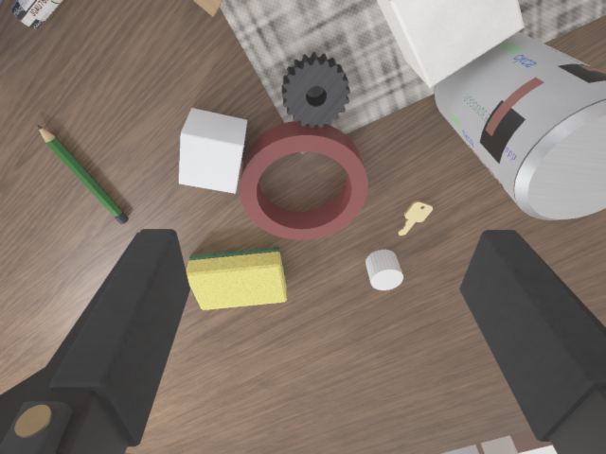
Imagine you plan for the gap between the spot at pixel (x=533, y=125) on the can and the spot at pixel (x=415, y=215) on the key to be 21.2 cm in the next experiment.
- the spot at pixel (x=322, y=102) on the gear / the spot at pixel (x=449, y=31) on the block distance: 8.8 cm
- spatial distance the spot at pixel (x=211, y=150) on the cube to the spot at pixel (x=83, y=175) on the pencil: 12.1 cm
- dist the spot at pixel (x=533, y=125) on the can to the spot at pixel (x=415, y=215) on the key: 17.7 cm
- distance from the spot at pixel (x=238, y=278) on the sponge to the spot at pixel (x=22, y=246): 20.6 cm
